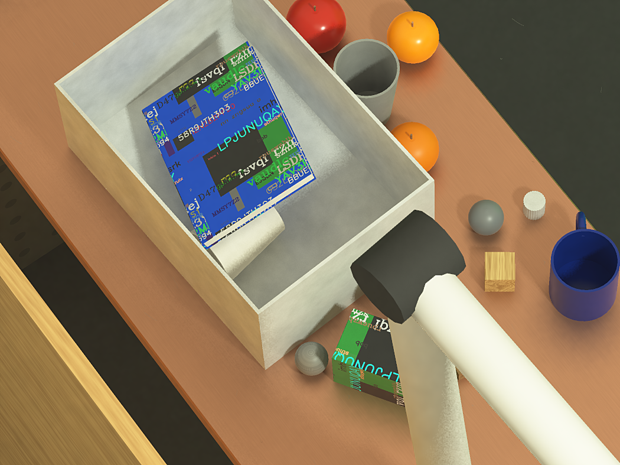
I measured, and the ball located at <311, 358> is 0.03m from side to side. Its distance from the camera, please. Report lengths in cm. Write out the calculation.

Actual span ≈ 3.0 cm (given)
Opposite edges: (294, 358), (328, 358)
Span in pixels = 328 - 294 = 34 px
Focal length ≈ 3470 px
Distance from the camera = focal length * actual span / span in pixels = 3470 * 3.0 / 34 = 306.2 cm
